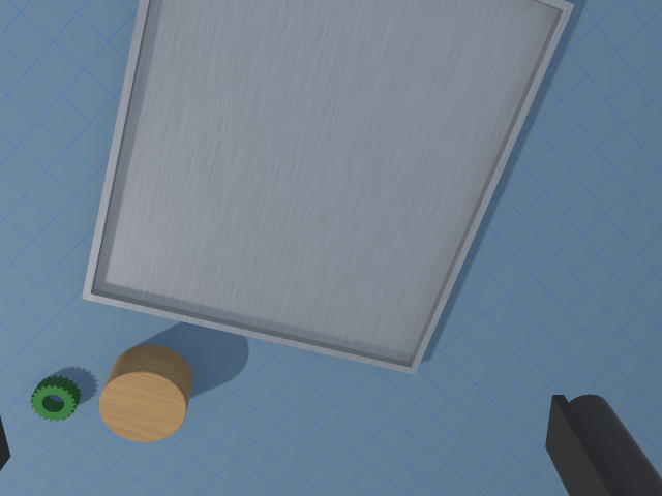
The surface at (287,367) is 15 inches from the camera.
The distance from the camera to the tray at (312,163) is 13 inches.
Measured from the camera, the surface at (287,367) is 15 inches away.
